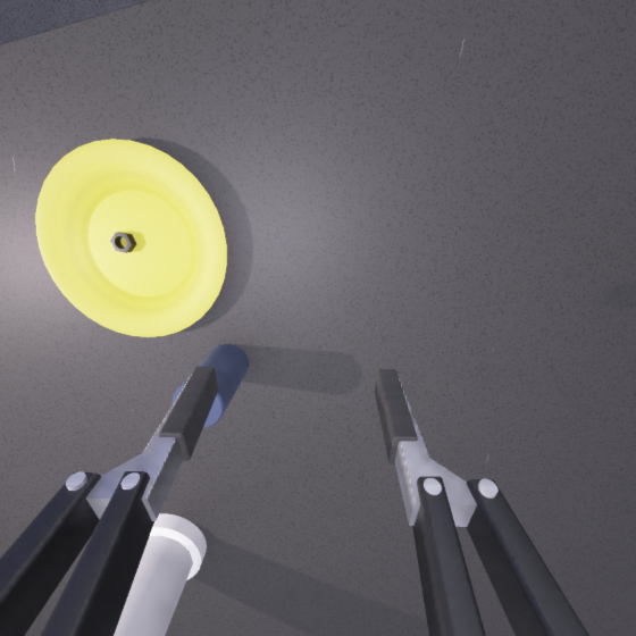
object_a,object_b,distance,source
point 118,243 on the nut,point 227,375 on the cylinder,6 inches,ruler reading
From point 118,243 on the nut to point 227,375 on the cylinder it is 6 inches.
